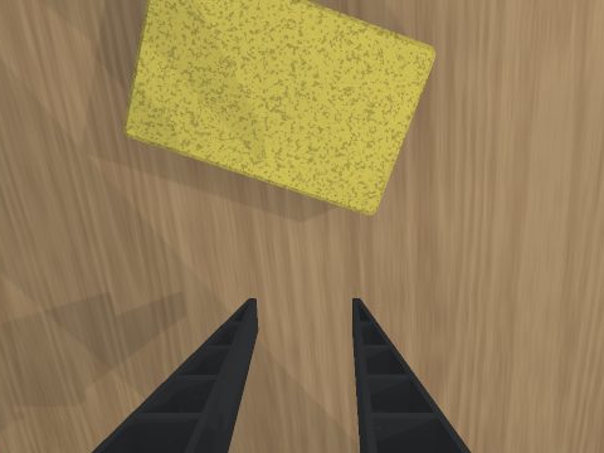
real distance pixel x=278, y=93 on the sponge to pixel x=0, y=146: 0.157 meters.
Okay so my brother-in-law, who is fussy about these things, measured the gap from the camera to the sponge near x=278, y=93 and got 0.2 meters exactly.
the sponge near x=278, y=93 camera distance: 0.2 meters.
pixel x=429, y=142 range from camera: 0.243 meters.
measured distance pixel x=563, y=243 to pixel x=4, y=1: 0.327 meters.
